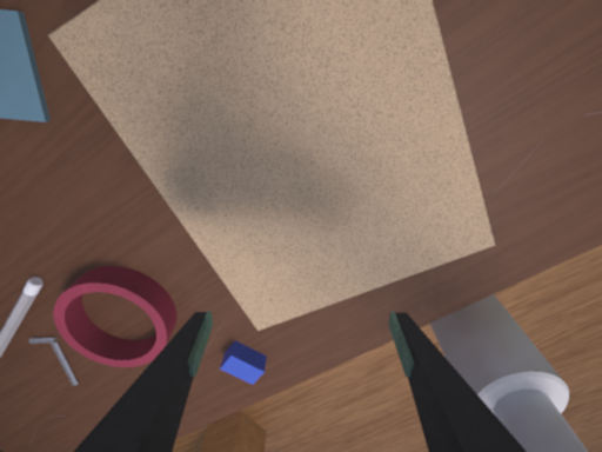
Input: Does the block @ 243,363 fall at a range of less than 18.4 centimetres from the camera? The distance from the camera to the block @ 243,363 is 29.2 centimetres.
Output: no
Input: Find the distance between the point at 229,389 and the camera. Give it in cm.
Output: approximately 33.5 centimetres
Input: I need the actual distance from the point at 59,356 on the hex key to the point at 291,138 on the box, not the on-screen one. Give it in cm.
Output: approximately 31.1 centimetres
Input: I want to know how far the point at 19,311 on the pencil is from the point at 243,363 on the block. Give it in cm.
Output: approximately 19.7 centimetres
